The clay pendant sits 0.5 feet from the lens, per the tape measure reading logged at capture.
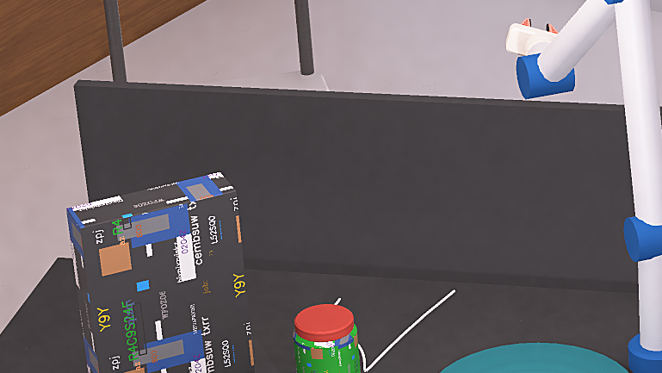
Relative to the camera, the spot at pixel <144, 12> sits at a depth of 22.5 feet.
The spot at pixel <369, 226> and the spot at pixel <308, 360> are 1.7 feet apart.
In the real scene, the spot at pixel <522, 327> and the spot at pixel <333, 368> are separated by 1 foot, point to point.
